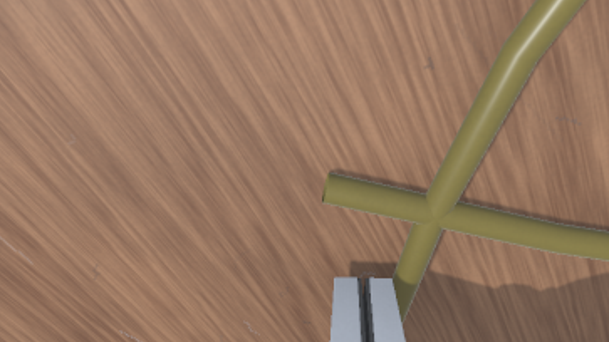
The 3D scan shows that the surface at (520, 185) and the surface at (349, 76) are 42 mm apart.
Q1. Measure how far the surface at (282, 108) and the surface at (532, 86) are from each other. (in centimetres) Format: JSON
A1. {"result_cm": 4.5}

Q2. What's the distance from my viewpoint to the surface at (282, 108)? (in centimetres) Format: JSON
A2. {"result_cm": 9.6}

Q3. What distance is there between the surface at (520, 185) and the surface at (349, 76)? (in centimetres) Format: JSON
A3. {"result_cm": 4.2}

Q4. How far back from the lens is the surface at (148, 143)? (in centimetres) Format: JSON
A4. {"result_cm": 10.3}

